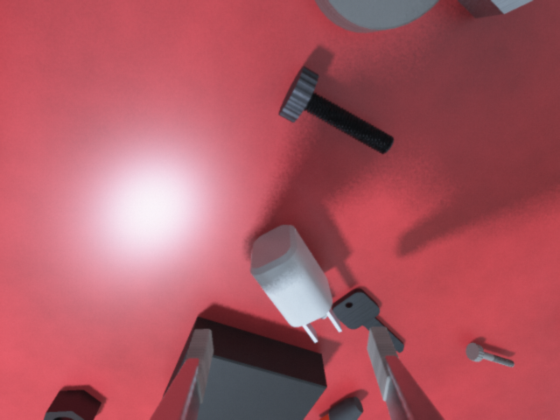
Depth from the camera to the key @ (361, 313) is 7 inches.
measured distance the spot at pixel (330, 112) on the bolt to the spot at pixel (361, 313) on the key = 4.3 inches
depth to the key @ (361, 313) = 7 inches
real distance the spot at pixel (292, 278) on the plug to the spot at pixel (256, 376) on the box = 2.7 inches
